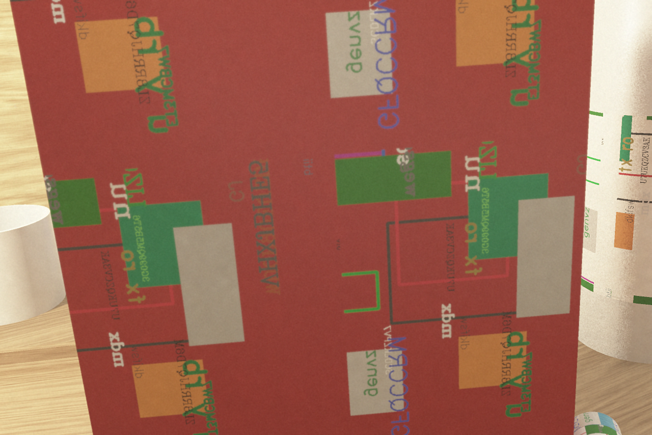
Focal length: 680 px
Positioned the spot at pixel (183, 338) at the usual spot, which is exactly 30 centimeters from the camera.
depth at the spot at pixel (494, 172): 29 centimeters
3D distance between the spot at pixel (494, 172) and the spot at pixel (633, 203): 21 centimeters
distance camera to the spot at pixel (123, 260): 29 centimeters
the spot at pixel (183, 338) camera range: 30 centimeters
